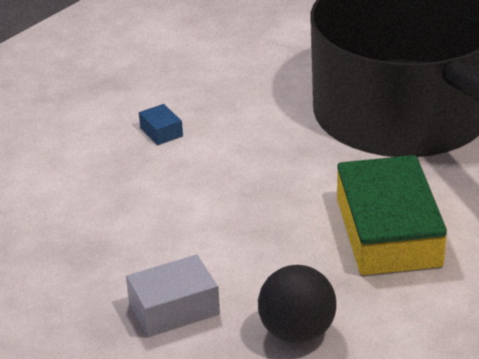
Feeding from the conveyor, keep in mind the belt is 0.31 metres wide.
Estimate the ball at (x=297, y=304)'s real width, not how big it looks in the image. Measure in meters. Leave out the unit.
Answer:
0.055
